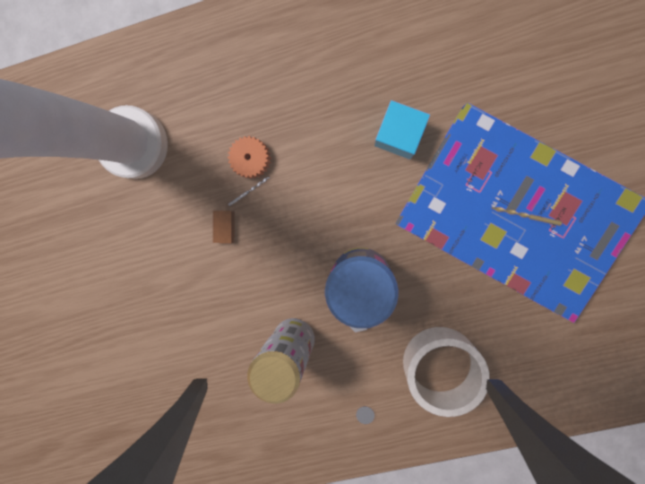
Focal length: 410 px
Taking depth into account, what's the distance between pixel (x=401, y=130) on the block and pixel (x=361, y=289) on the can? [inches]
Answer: 7.3 inches
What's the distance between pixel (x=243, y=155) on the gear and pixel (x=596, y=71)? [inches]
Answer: 16.8 inches
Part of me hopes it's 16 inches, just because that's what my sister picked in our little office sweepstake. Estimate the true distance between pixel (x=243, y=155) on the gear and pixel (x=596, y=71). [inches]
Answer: 16.8 inches
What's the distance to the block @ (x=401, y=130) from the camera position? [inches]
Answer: 17.8 inches
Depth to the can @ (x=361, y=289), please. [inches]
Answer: 16 inches
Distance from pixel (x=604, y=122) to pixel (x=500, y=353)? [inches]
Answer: 11.8 inches
